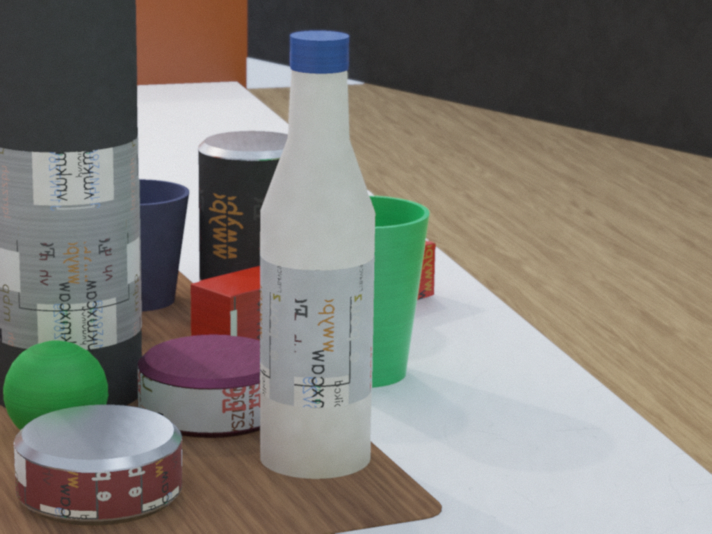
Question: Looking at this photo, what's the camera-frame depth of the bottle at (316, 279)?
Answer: 972 mm.

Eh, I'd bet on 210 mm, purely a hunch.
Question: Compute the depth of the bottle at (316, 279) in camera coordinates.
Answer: 972 mm.

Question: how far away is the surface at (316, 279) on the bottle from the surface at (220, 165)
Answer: 301 mm.

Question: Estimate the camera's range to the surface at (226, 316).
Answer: 1190 mm.

